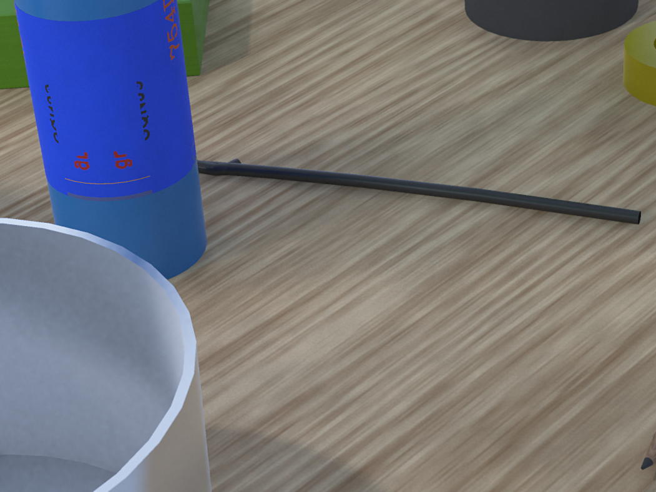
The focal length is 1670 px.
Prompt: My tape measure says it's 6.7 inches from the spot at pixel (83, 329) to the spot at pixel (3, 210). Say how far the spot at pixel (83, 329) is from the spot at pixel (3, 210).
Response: 6.7 inches.

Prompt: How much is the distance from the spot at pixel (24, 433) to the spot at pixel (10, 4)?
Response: Approx. 10.2 inches.

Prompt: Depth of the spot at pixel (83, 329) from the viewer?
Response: Approx. 17.5 inches.

